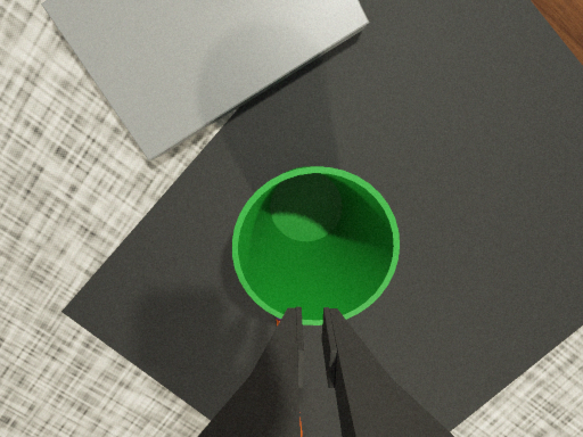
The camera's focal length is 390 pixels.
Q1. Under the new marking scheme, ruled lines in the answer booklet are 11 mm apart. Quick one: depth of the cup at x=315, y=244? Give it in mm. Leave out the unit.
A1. 282

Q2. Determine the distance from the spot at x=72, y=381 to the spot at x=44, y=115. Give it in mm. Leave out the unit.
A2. 215

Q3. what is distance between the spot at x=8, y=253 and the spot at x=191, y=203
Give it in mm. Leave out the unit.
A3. 146

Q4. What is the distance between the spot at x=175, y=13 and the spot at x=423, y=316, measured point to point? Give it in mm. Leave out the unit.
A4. 279

